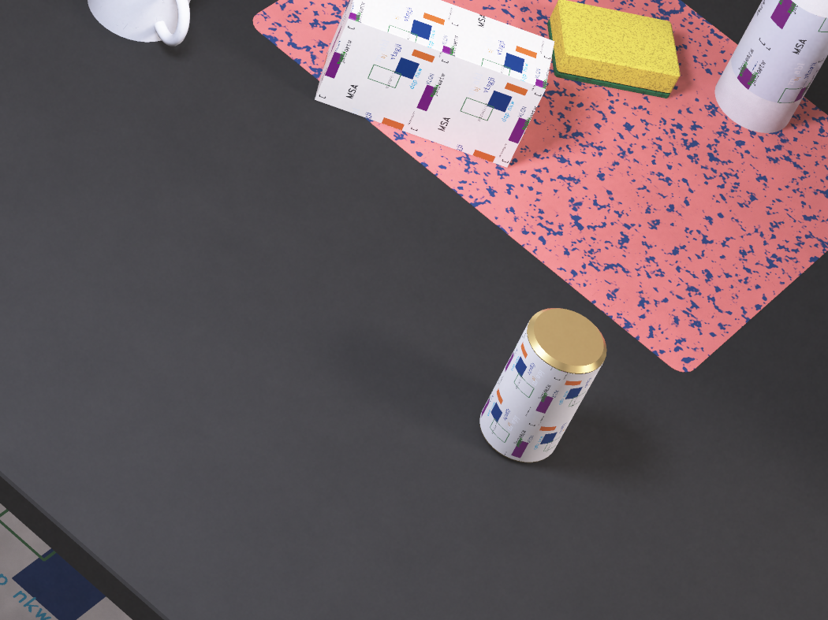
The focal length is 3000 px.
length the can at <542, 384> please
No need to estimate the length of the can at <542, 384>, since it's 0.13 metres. 0.13 metres.
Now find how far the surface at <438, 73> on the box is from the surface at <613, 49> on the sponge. 0.23 metres
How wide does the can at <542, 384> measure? 0.06 metres wide.
